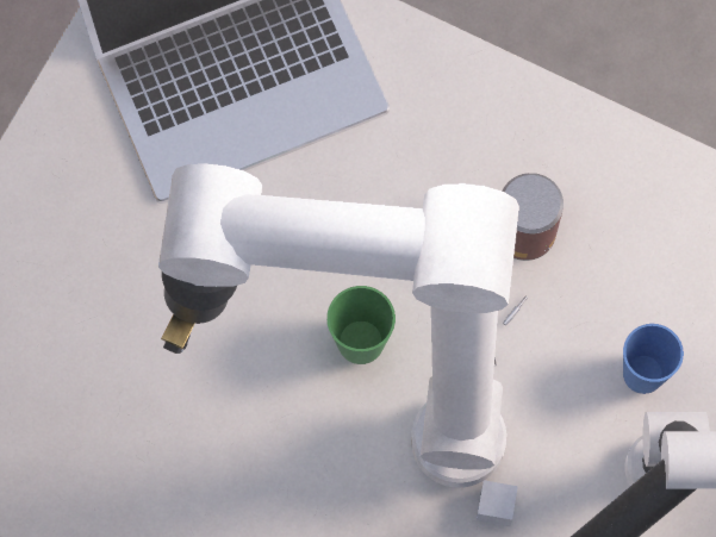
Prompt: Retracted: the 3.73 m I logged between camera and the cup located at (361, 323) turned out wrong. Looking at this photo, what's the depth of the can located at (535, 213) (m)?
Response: 2.68 m.

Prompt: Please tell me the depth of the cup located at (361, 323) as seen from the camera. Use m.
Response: 2.75 m.

